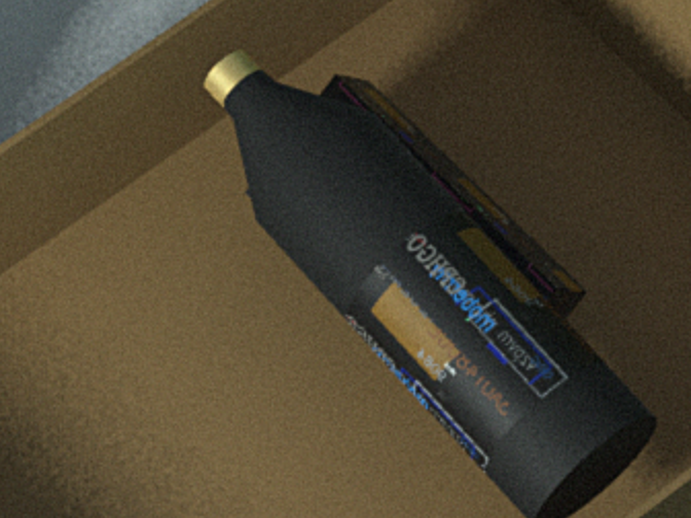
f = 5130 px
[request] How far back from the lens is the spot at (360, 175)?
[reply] Approximately 2.77 m
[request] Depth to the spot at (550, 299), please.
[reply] Approximately 2.8 m
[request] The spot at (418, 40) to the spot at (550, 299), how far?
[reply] Approximately 0.25 m
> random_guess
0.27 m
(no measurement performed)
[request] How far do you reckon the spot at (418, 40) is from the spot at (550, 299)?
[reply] Approximately 0.25 m
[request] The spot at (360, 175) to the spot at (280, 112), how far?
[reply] Approximately 0.06 m
